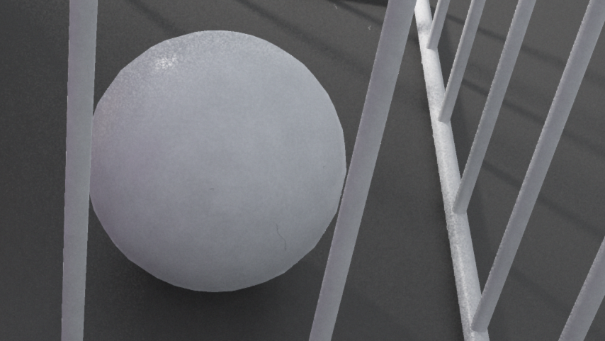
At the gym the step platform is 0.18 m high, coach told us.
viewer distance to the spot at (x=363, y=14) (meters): 0.394
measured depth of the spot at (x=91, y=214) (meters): 0.277
